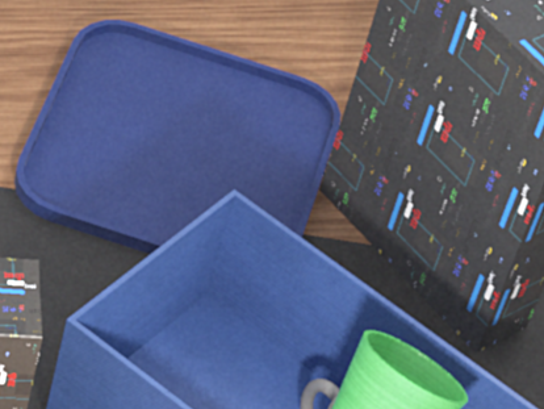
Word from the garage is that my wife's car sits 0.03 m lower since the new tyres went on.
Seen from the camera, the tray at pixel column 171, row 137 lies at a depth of 2.32 m.
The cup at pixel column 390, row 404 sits 1.94 m from the camera.
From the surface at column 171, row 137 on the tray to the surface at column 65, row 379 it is 0.35 m.
